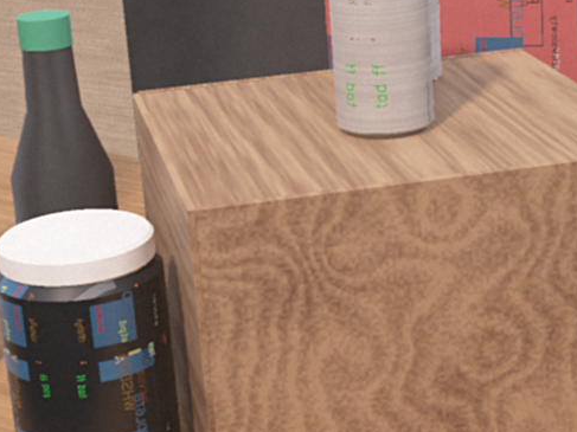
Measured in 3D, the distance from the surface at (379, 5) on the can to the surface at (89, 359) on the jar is 0.234 m.
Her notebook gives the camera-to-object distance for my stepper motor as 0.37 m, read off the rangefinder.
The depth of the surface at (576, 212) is 0.798 m.
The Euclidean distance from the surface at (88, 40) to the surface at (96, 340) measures 4.448 m.
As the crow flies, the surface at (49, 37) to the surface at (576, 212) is 0.31 m.
